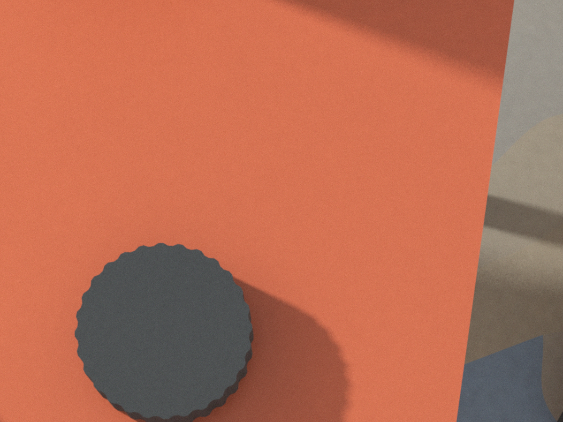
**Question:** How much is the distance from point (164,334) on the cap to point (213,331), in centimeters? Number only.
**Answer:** 1

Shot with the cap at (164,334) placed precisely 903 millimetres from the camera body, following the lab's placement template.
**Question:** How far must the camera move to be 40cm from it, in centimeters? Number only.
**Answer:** 50.3

